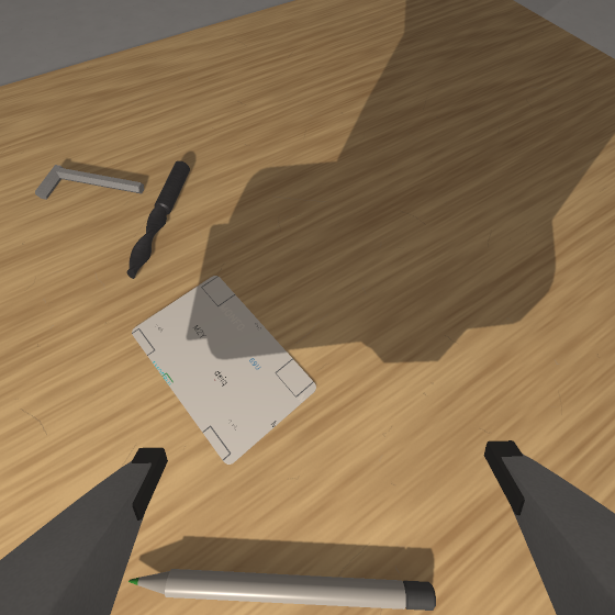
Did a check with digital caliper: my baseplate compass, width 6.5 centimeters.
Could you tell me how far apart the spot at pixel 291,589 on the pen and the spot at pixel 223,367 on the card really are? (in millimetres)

94 millimeters.

